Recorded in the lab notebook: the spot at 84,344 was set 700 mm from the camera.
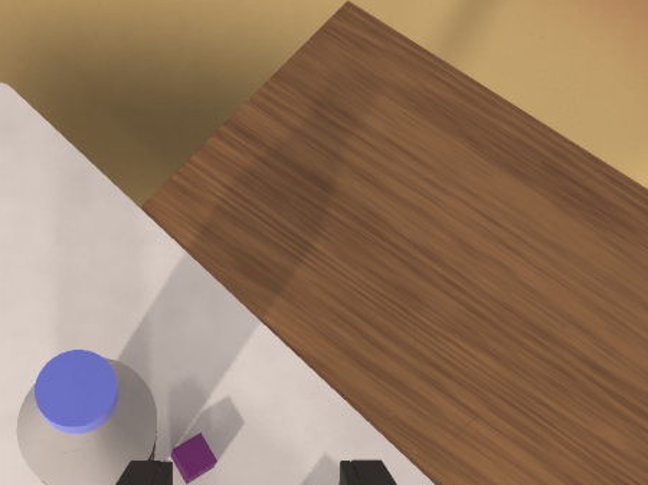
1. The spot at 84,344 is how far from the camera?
700 mm.
